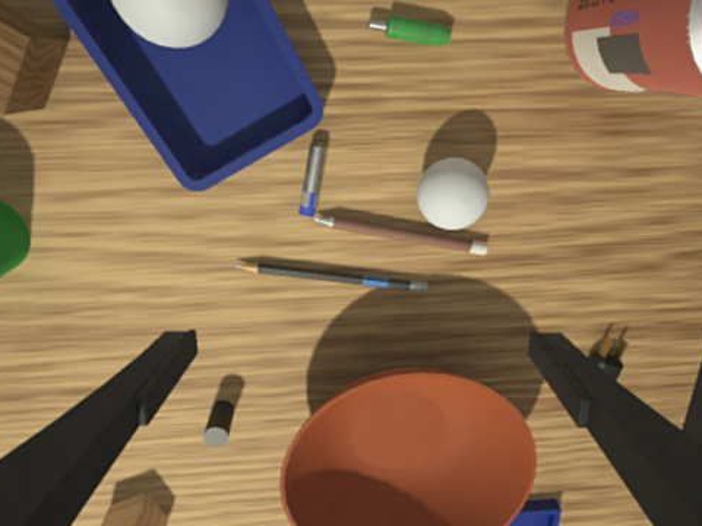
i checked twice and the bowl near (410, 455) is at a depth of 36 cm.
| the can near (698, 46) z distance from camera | 17.3 cm |
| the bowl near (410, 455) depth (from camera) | 36 cm |
